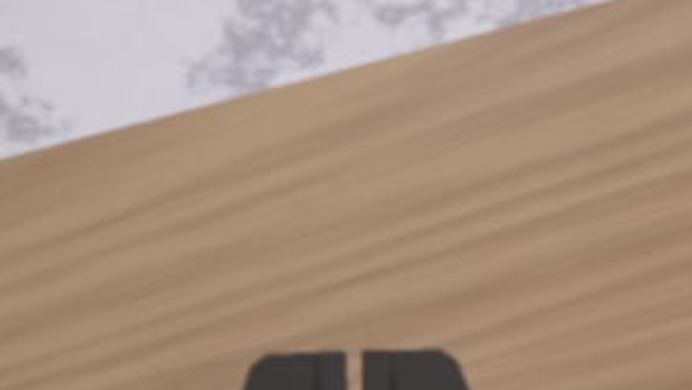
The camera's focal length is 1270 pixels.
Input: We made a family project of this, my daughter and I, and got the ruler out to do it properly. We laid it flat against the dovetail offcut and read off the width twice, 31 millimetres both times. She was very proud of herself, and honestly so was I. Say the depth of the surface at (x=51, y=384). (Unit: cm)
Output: 36.6 cm
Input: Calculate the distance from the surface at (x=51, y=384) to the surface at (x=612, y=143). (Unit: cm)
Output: 17.4 cm
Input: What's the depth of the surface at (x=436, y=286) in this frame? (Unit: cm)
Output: 33.9 cm
